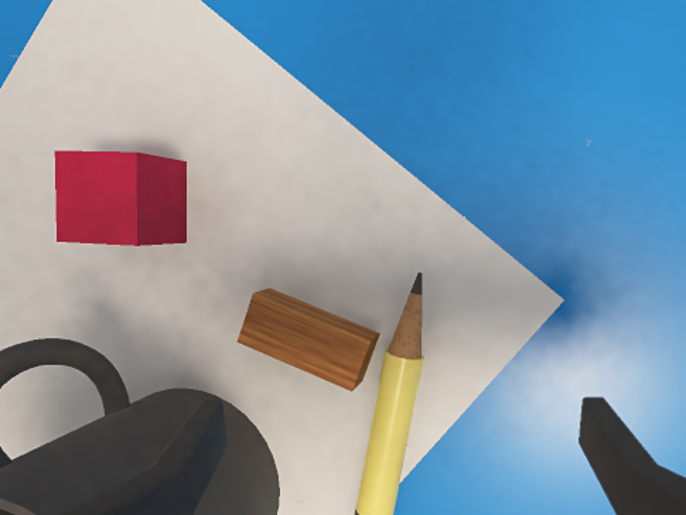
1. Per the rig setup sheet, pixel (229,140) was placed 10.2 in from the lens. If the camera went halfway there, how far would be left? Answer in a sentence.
That would be 5.1 in.
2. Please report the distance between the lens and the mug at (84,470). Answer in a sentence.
The depth is 7.5 in.
